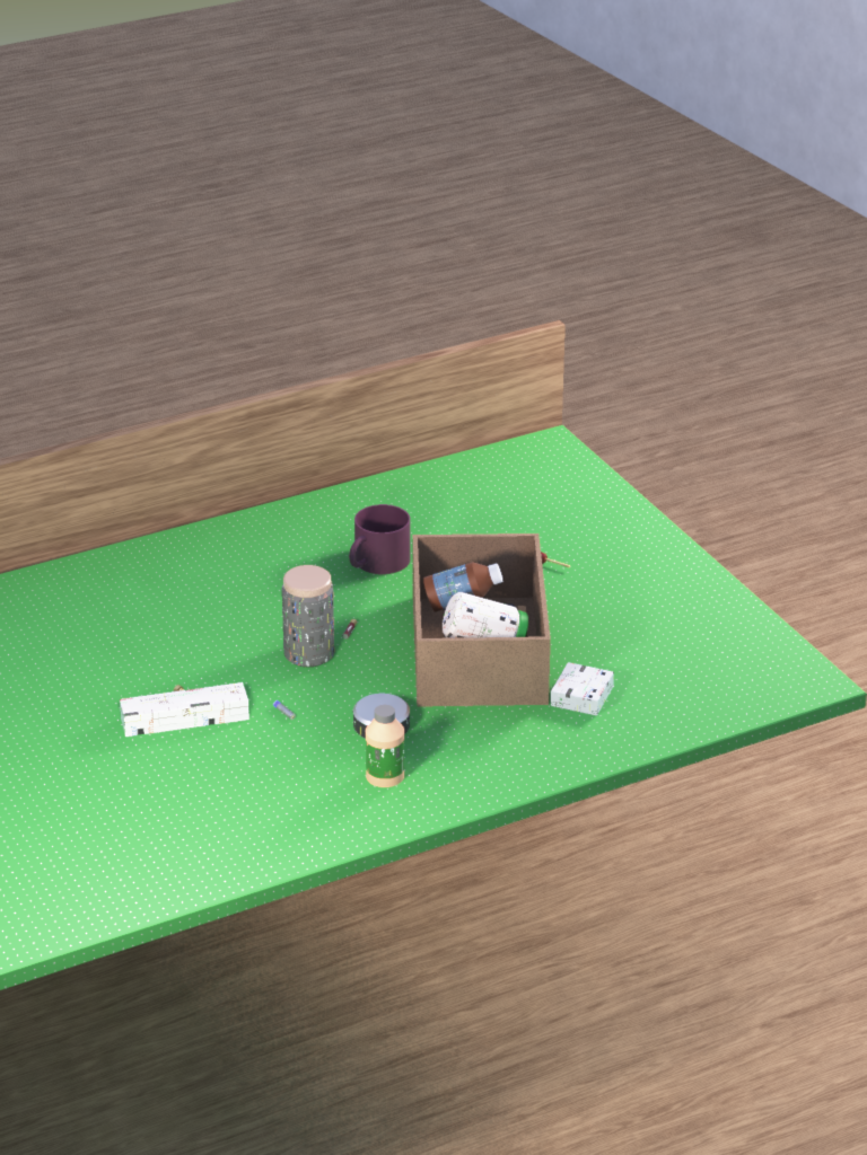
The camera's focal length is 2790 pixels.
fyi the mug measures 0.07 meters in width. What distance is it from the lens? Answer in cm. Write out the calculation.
Real size = 7.0 cm, as given
Endpoints: (355, 539), (410, 539)
Apparent size = 410 - 355 = 55 px
Depth = focal length × real size / apparent size = 2790 × 7.0 / 55 = 355.1 cm
